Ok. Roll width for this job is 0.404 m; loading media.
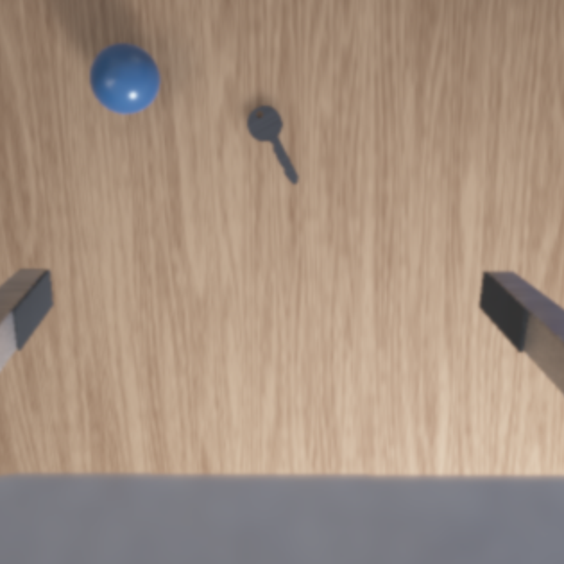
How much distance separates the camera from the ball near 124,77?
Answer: Its depth is about 0.292 m.
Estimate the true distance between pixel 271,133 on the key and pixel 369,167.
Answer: About 0.06 m apart.
